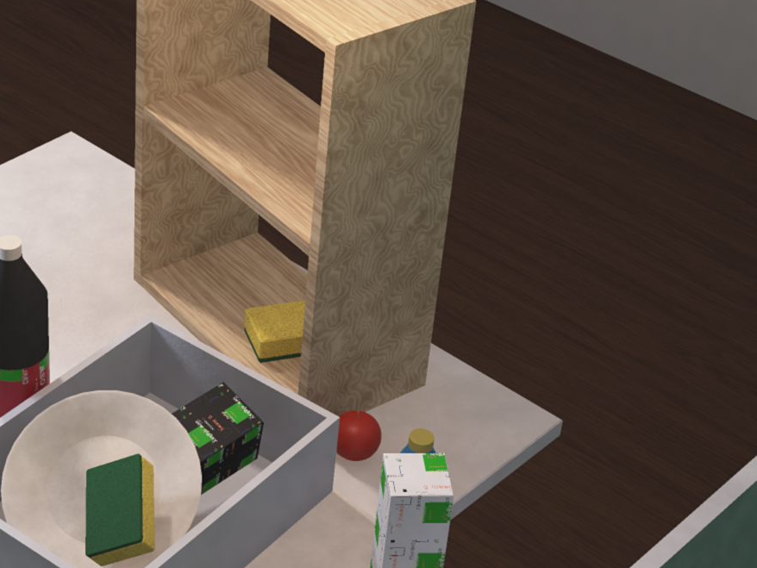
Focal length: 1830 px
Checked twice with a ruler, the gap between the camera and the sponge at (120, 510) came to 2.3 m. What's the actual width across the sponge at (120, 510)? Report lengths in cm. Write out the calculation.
Depth: about 230.0 cm (your figure)
Endpoints: (86, 510), (154, 509)
Apparent size = sqrt((154 - 86)^2 + (510 - 509)^2) = 68 px
Real size = depth * apparent size / focal length = 230.0 * 68 / 1830 = 8.5 cm
